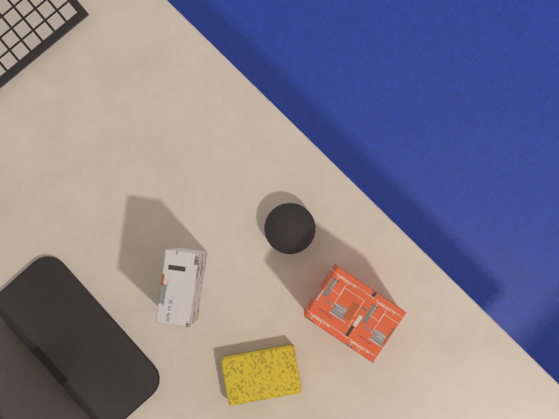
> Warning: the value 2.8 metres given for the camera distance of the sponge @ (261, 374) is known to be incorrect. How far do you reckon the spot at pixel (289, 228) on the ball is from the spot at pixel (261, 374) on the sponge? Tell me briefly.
Looks like 0.18 metres.
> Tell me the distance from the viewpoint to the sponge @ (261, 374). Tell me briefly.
About 2.01 metres from the camera.
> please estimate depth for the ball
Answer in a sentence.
Its depth is about 1.98 metres.
